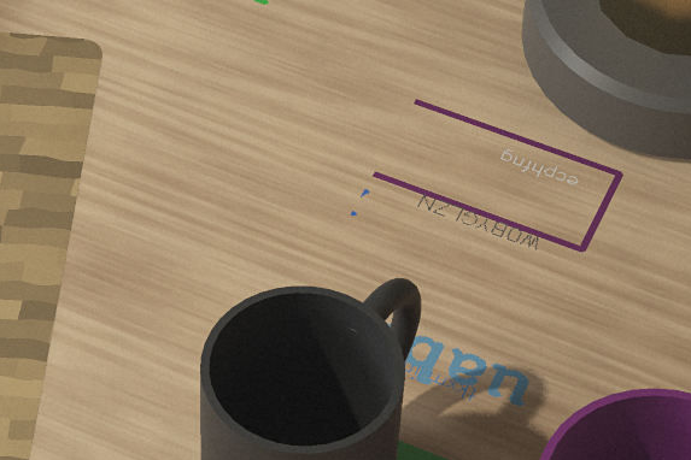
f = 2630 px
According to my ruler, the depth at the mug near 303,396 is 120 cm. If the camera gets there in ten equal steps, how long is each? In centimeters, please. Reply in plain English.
It works out to 12 cm.

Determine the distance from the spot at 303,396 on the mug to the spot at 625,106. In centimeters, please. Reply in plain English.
It comes to 23.8 cm.

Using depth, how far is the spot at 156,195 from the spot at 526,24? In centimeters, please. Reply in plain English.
Straight line: 21.3 cm.

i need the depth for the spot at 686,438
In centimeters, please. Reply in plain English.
The camera is 114.5 cm from the spot at 686,438.

